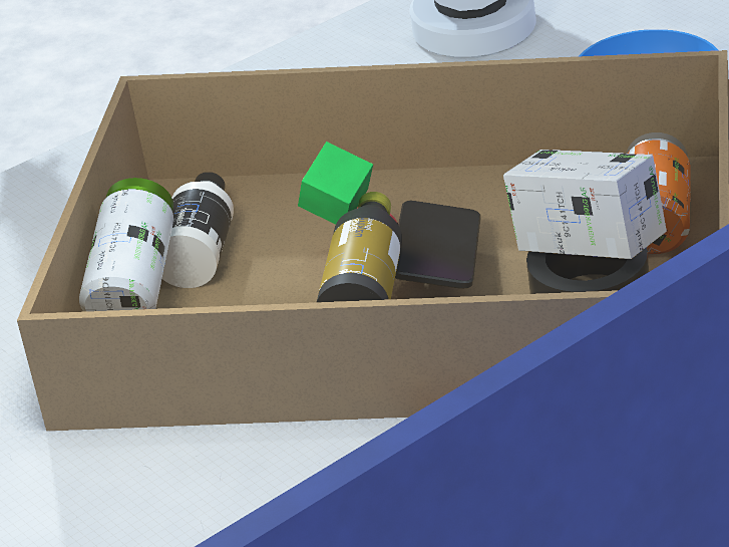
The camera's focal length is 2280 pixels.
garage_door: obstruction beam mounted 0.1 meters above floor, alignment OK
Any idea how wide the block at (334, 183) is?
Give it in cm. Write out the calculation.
Distance ≈ 205.6 cm
Edge pixels: (308, 171), (359, 197)
Span in pixels = sqrt((359 - 308)^2 + (197 - 171)^2) = 57 px
True span = distance * span in pixels / focal length = 205.6 * 57 / 2280 = 5.1 cm
